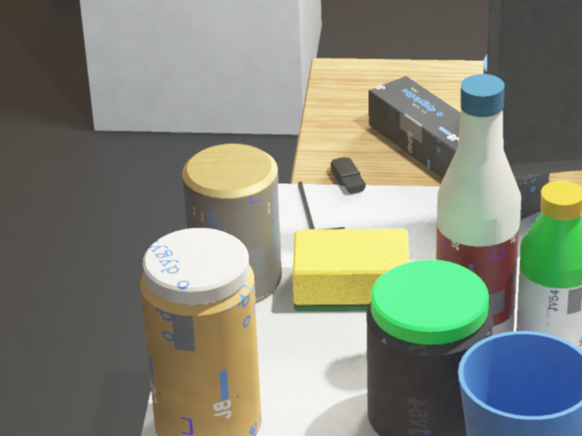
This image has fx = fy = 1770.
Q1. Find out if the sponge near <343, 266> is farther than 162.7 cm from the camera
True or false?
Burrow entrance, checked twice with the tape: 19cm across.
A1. False

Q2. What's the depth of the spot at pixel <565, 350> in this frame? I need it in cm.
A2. 119.2 cm

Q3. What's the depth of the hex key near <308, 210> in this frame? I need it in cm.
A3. 150.9 cm

